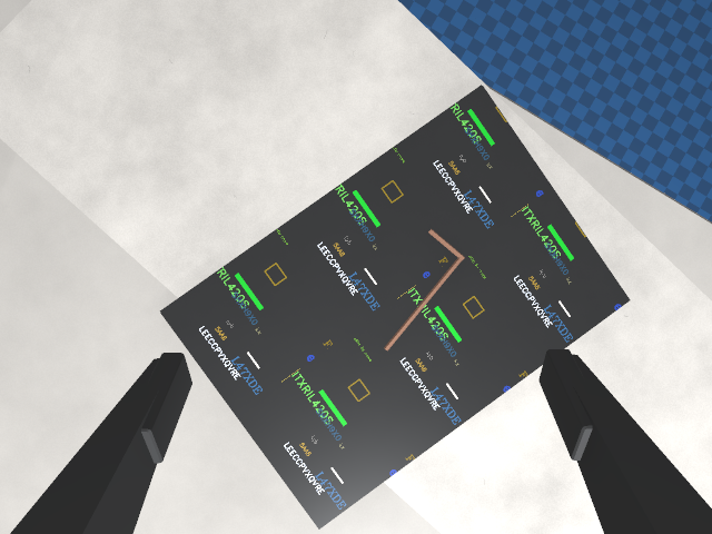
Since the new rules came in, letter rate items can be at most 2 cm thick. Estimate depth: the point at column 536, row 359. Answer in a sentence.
The distance from the camera to the point at column 536, row 359 is 30 cm.
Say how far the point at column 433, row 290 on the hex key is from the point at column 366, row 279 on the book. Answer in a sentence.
The segment joining the point at column 433, row 290 on the hex key and the point at column 366, row 279 on the book has a length of 4.1 cm.
